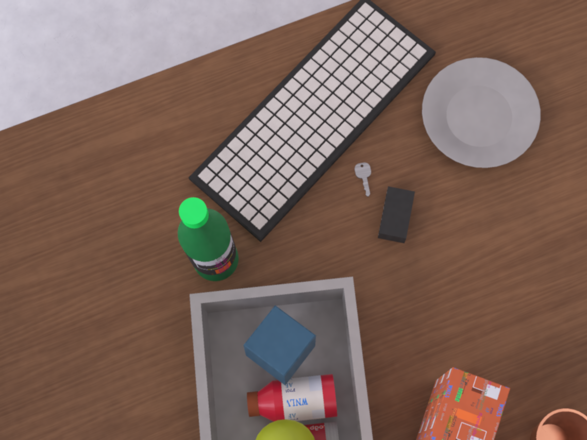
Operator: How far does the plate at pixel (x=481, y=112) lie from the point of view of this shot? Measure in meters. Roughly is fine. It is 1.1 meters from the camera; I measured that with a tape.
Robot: Based on your figure, 1.1 meters.
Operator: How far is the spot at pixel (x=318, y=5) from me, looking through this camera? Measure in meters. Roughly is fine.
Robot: That's 1.94 meters.
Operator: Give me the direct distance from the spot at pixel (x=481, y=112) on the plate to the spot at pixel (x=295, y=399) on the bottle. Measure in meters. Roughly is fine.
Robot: Straight line: 0.41 meters.
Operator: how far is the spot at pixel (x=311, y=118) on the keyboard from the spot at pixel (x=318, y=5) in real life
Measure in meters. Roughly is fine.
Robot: It comes to 0.91 meters.
